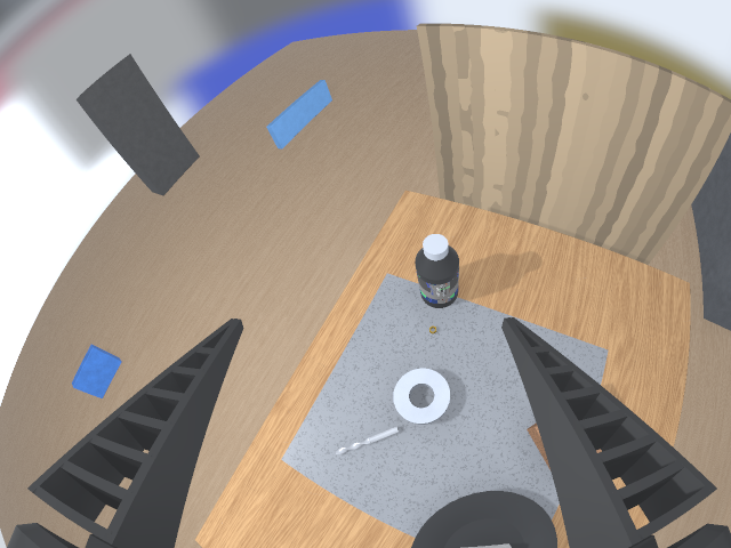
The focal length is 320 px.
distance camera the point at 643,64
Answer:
27.1 centimetres
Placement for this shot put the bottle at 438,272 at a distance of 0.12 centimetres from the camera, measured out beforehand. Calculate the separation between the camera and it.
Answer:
It looks closer to 37.4 centimetres, so I'd double-check that 0.12 centimetres.
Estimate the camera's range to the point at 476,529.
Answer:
27.5 centimetres
